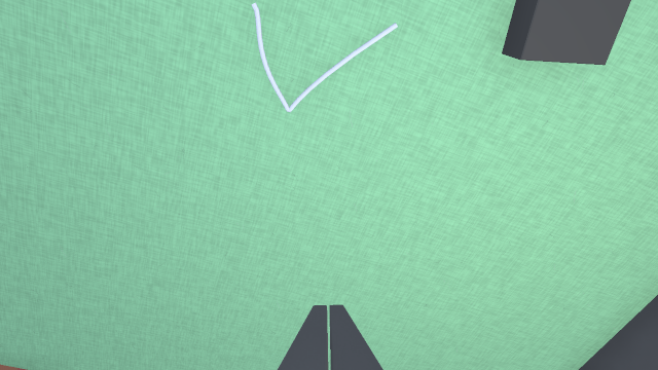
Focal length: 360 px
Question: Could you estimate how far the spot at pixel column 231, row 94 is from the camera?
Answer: 338mm

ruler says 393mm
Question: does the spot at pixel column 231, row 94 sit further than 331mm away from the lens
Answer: Yes

